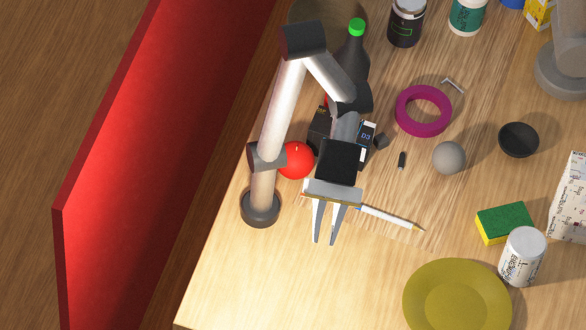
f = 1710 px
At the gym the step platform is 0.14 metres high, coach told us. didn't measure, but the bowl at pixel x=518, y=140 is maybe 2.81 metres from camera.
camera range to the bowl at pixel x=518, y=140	3.4 metres.
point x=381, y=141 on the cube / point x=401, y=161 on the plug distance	0.06 metres.
